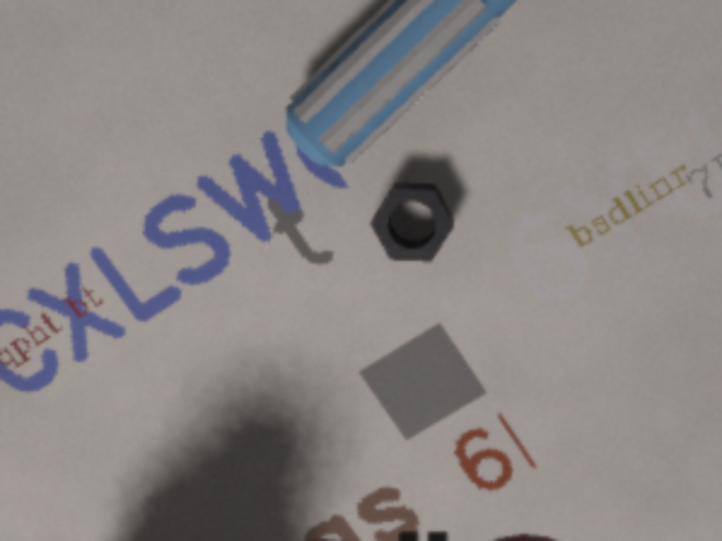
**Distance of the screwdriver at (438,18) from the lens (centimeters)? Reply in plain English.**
21.6 centimeters.

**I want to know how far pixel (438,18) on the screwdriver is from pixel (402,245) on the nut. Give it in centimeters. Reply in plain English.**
Roughly 5.1 centimeters in a straight line.

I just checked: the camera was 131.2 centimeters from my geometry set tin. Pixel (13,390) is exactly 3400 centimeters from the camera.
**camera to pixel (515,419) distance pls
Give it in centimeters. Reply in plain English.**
It's about 25.5 centimeters away.

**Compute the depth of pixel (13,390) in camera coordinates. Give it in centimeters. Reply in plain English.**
About 26.6 centimeters, going by the photo. Is 3400 centimeters a typo?

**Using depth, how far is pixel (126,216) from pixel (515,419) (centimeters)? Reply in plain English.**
Somewhere around 10.2 centimeters.

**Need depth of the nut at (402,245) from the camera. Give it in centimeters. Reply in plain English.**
The nut at (402,245) sits about 24 centimeters away.

